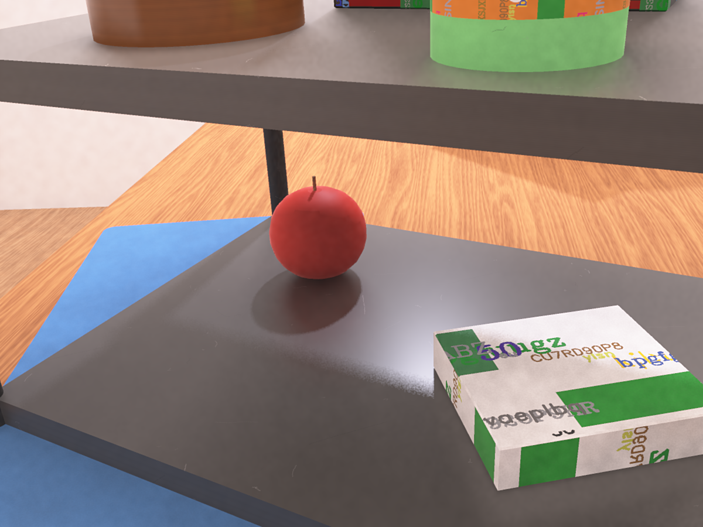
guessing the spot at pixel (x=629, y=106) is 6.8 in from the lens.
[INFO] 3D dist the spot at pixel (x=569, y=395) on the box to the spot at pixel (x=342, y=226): 7.8 in
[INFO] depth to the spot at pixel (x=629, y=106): 7.1 in
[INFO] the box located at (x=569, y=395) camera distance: 13.5 in
